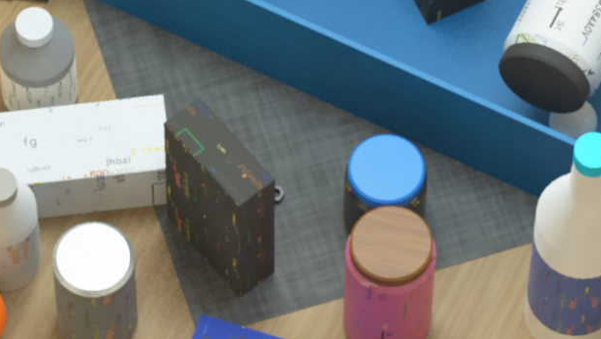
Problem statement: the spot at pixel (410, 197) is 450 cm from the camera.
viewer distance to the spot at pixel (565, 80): 452 cm
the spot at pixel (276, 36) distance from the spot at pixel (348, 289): 29 cm
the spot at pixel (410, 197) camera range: 450 cm
